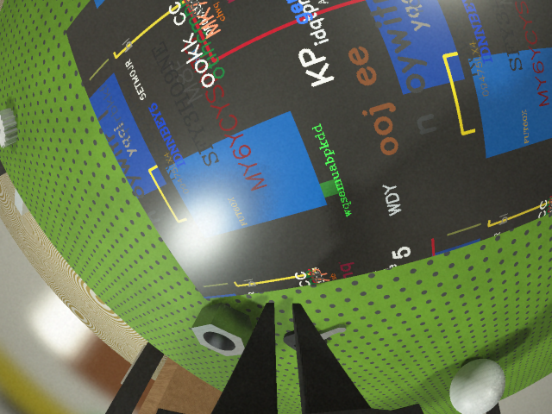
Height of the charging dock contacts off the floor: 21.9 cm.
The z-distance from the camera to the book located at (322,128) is 7 cm.
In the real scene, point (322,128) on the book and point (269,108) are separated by 1.7 cm, point to point.
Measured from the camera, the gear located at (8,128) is 12.9 cm away.
